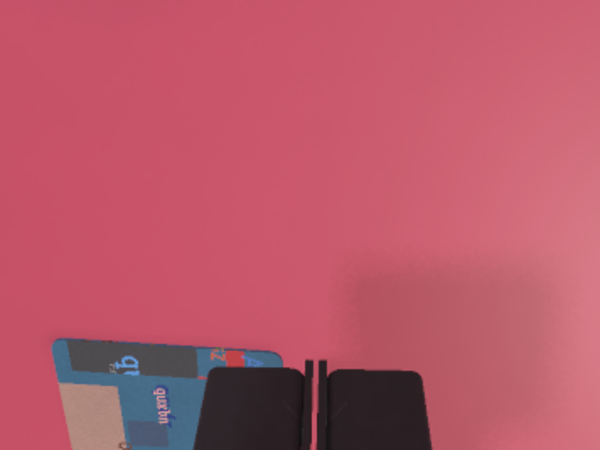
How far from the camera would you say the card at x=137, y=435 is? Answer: 19.3 cm
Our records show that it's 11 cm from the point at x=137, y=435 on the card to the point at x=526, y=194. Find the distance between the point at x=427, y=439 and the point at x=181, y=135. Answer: 8.5 cm
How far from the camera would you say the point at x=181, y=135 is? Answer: 14.6 cm
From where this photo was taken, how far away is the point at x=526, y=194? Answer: 14.7 cm
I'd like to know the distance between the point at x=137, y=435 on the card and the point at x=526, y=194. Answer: 11 cm
